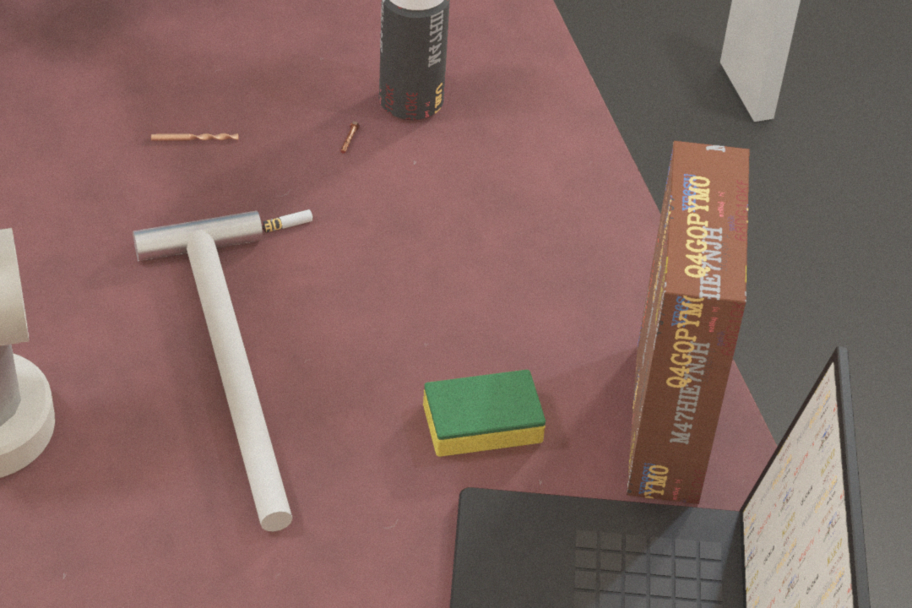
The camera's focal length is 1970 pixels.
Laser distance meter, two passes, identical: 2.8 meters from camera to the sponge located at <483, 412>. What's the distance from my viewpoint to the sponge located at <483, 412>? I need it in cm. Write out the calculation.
Distance from the camera = 280.0 cm, as given
So the depth is 280.0 cm.
